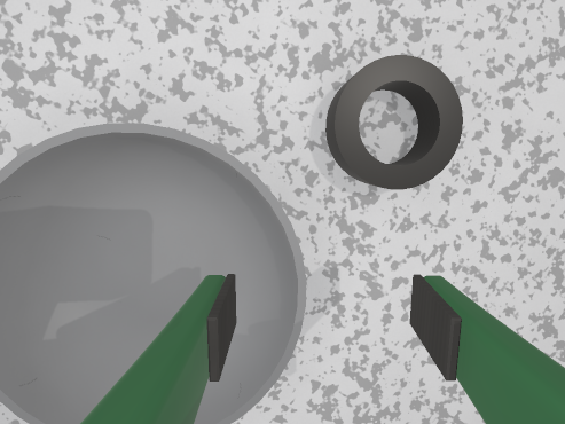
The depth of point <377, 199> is 15.2 cm.
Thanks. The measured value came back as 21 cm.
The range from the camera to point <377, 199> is 21 cm.
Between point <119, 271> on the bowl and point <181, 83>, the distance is 11.3 cm.
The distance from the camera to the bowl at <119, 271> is 20.3 cm.
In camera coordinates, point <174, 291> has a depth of 20.7 cm.
